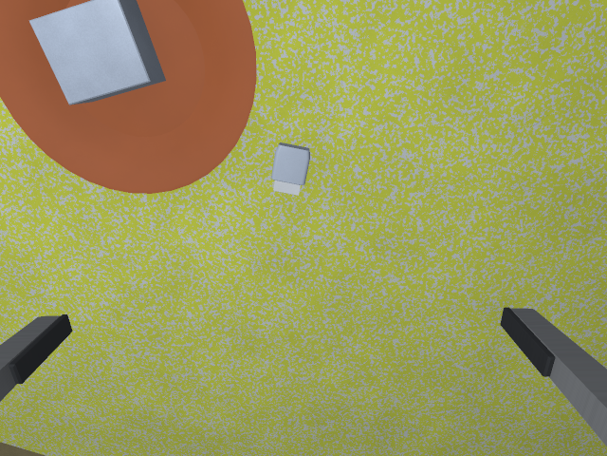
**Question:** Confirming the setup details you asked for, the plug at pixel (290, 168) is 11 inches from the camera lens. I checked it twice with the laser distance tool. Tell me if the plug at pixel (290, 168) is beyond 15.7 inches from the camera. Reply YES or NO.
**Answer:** NO

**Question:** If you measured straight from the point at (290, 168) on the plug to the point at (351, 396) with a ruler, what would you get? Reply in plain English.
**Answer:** The point at (290, 168) on the plug and the point at (351, 396) are 10.2 inches apart.

